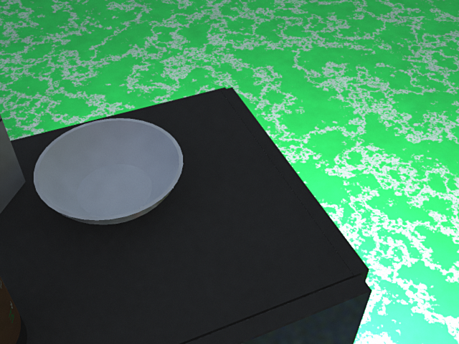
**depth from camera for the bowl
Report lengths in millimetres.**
434 mm

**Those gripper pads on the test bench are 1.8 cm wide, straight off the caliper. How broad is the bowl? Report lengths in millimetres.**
109 mm

